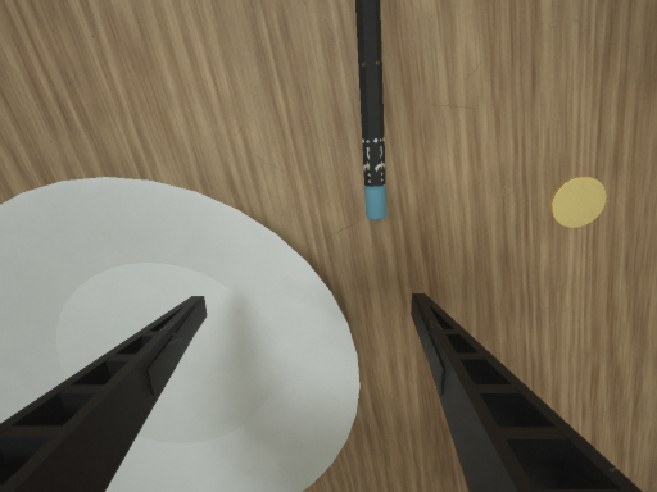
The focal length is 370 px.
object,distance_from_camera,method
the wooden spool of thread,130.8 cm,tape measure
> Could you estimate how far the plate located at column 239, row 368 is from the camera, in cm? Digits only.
17.2
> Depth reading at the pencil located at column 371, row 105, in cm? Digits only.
12.9
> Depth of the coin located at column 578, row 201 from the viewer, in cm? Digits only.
14.6
